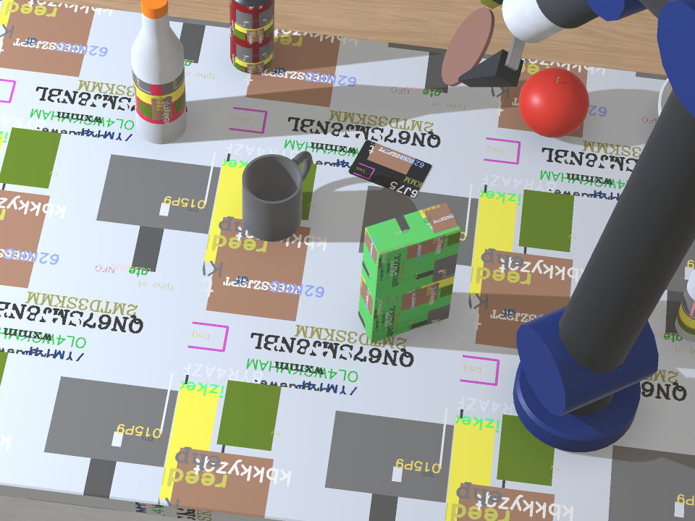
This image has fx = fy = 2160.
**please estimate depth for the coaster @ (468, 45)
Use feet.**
7.5

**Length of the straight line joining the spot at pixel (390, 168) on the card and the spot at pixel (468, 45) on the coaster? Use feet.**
1

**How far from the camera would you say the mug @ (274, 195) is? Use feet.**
8.3

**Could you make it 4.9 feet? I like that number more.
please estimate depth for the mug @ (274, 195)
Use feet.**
8.3

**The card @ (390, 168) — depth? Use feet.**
8.4

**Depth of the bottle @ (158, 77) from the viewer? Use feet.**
8

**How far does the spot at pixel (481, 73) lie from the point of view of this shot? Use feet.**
7.2

